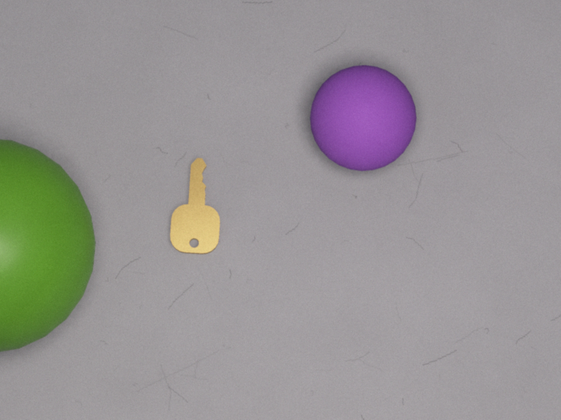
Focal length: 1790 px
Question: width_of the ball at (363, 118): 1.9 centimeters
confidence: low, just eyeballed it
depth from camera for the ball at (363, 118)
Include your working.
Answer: True size ≈ 4.2 cm
Edges: (313, 99), (412, 136)
Apparent size = sqrt((412 - 313)^2 + (136 - 99)^2) = 106 px
Depth = focal length * true size / apparent size = 1790 * 4.2 / 106 = 70.9 cm
